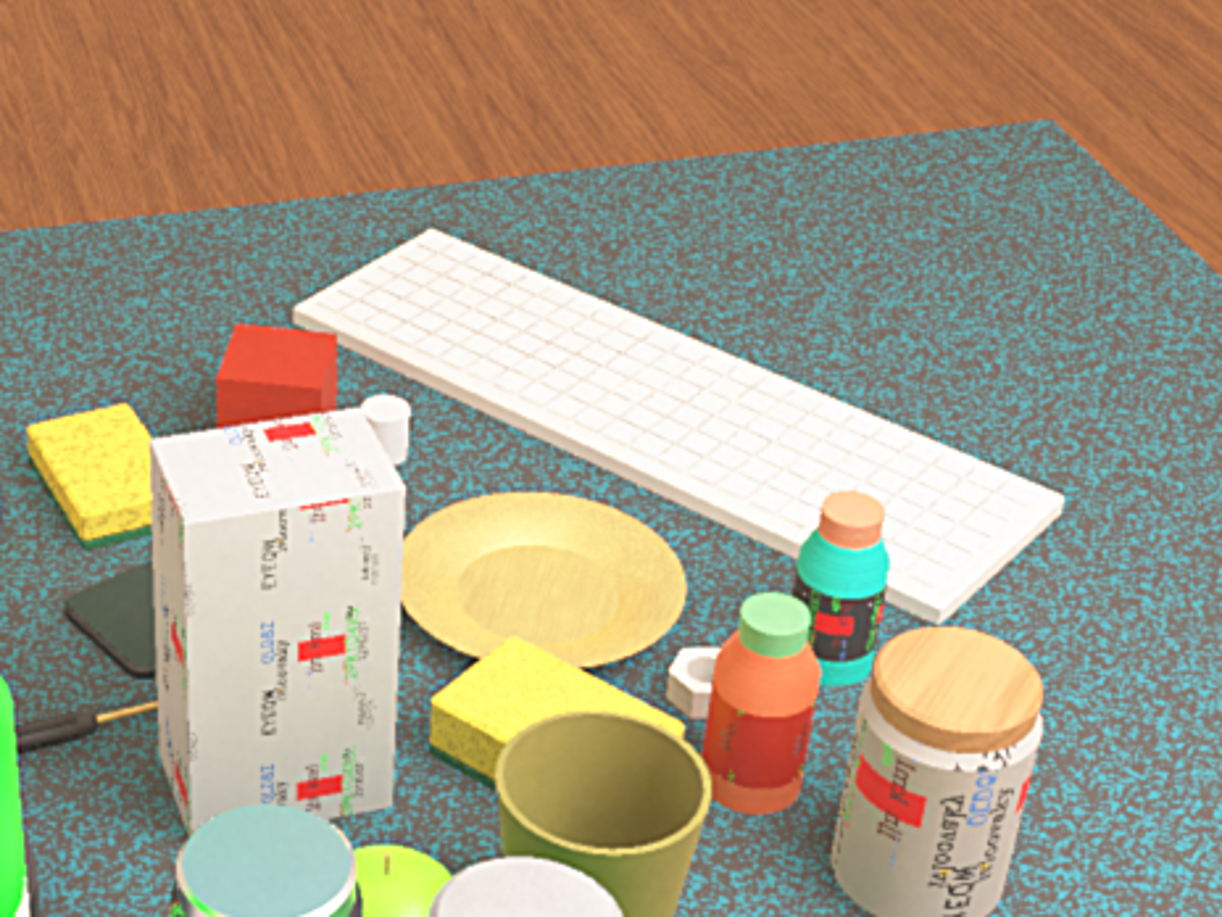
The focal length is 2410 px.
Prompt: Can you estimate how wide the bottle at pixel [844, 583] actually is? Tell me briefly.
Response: Looks like 4 centimeters.

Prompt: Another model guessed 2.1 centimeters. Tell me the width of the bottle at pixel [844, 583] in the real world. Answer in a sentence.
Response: That'd be about 4 centimeters.

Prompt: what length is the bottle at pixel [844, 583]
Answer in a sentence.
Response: It measures roughly 9.8 centimeters.

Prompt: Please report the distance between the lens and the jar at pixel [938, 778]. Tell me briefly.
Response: Somewhere near 98.3 centimeters.

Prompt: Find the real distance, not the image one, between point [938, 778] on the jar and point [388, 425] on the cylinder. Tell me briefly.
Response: About 41.8 centimeters apart.

